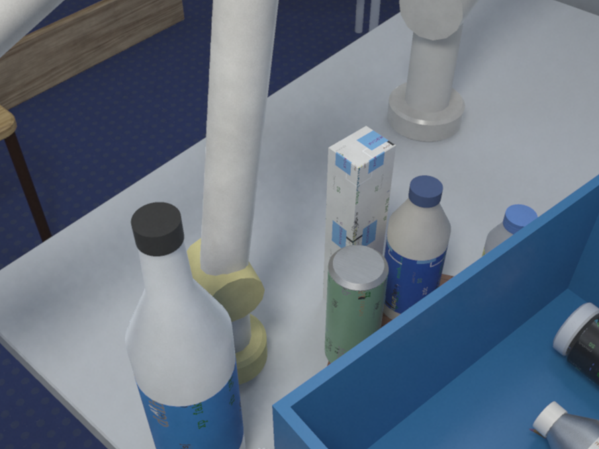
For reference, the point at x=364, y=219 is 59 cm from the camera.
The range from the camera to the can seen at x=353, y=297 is 55.4 cm.
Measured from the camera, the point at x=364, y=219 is 59 cm away.
